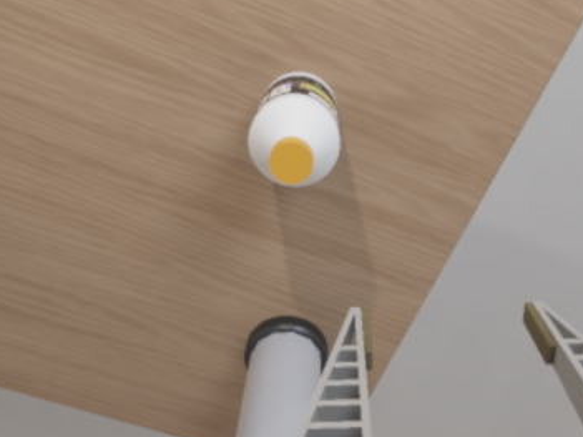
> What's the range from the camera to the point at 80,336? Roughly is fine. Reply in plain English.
In camera coordinates, the point at 80,336 has a depth of 63 centimetres.
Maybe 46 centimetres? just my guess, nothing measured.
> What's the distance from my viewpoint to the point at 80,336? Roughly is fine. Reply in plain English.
The point at 80,336 has a depth from the camera of 63 centimetres.
